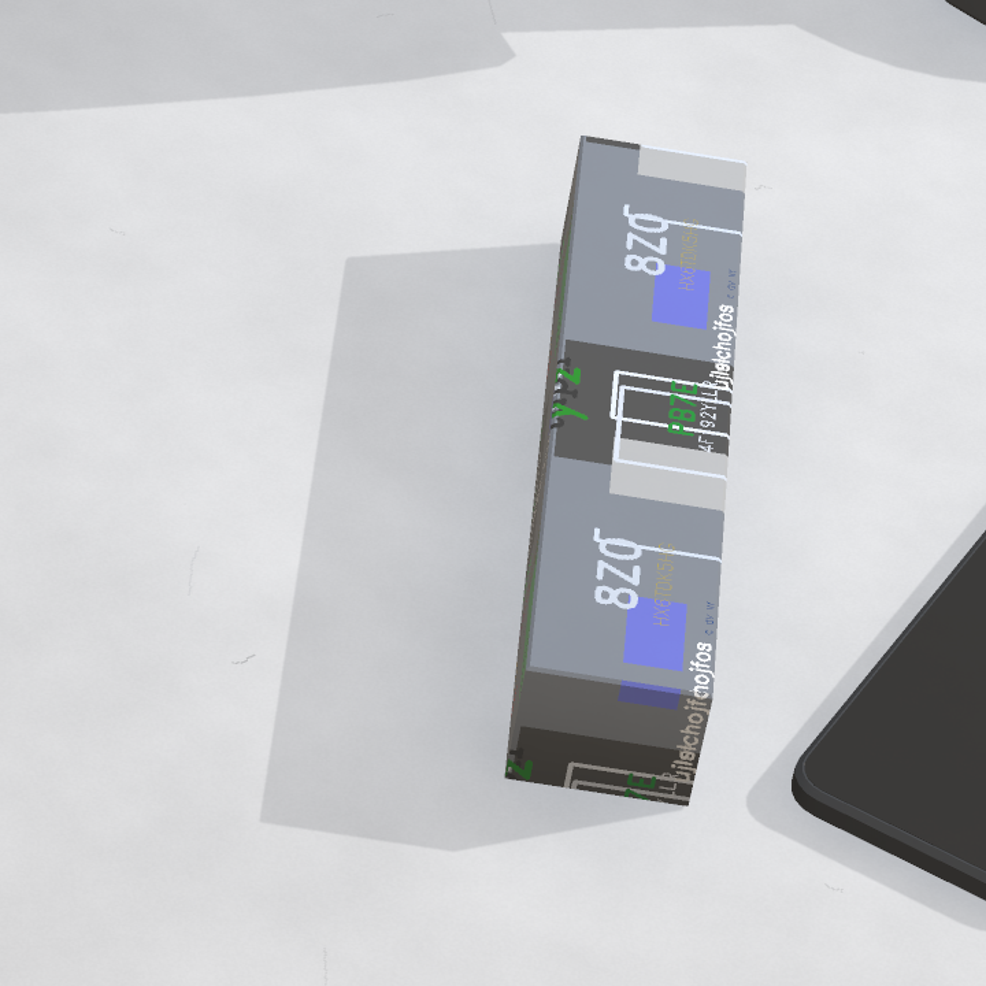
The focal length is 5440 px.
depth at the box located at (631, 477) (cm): 129
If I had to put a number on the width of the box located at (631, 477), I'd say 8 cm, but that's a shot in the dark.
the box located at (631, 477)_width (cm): 4
